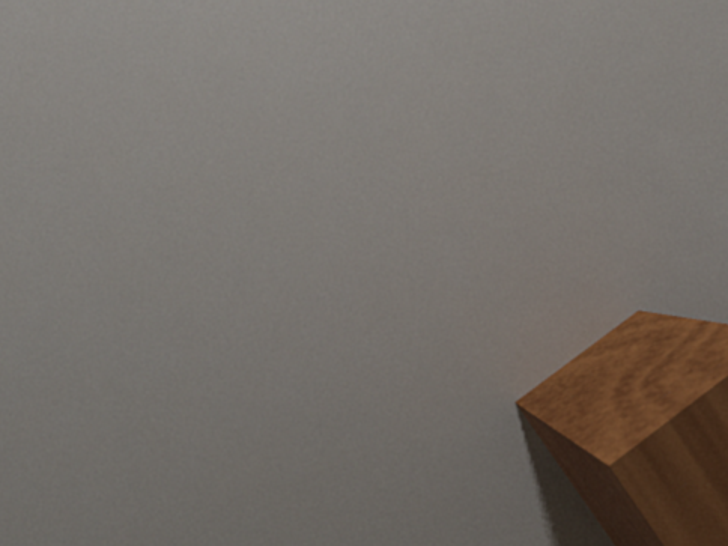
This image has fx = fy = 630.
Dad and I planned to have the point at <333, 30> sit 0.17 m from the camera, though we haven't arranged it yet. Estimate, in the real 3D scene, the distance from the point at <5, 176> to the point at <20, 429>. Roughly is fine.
about 0.07 m

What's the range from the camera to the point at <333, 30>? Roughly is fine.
about 0.19 m

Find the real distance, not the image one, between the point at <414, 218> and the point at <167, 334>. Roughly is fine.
about 0.08 m

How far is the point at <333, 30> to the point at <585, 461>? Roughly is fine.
about 0.14 m

